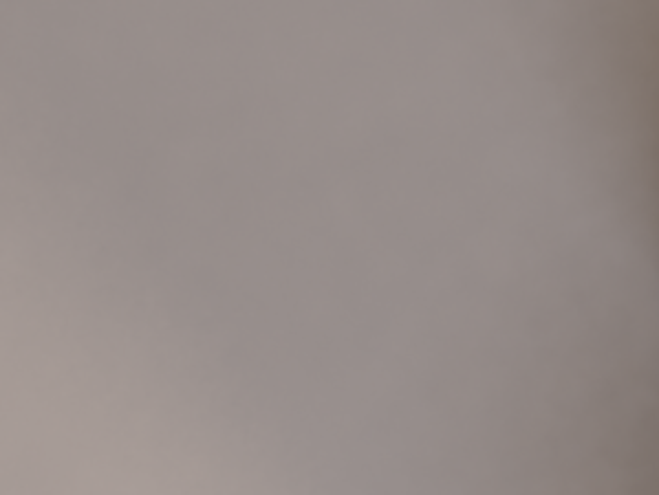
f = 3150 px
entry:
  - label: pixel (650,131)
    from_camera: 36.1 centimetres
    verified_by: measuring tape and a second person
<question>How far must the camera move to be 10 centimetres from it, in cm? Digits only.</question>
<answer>26.1</answer>
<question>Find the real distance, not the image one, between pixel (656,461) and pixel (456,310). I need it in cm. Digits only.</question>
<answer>2.8</answer>
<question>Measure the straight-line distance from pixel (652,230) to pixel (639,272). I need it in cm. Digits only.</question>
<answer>0.5</answer>
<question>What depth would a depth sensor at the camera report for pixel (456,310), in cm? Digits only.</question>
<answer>35.7</answer>
